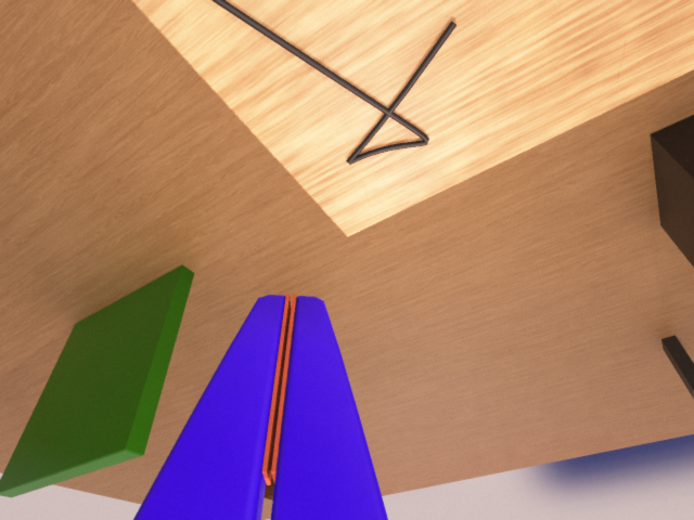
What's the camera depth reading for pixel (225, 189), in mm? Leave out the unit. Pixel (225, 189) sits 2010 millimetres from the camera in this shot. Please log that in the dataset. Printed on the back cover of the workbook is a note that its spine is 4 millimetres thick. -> 2010
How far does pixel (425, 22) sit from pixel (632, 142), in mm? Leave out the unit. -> 1942
